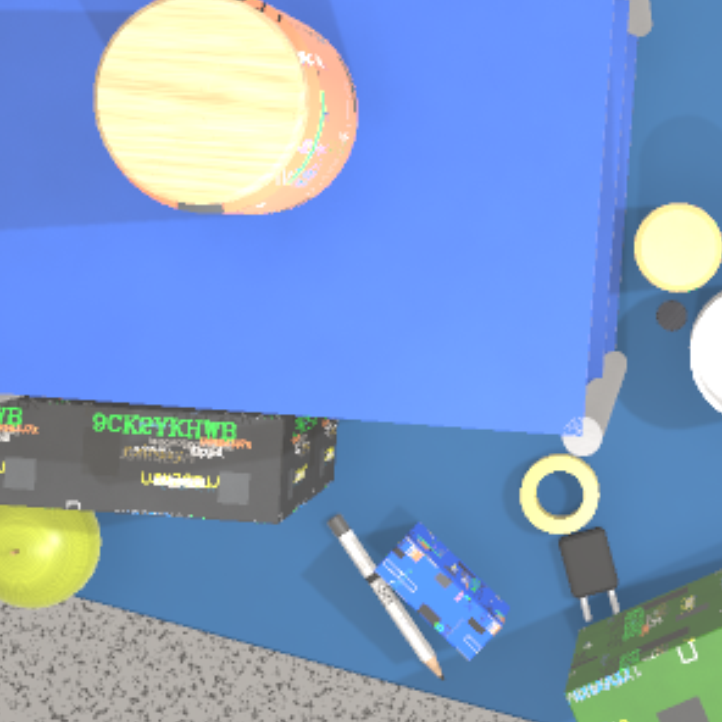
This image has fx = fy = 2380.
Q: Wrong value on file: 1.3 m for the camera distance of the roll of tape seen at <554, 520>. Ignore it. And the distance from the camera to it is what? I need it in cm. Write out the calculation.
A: Physical size ≈ 5.1 cm
Edge pixels: (531, 521), (586, 466)
Apparent size = √((586 − 531)² + (521 − 466)²) = 78 px
Distance from the camera = focal length × physical size / apparent size = 2380 × 5.1 / 78 = 155.6 cm
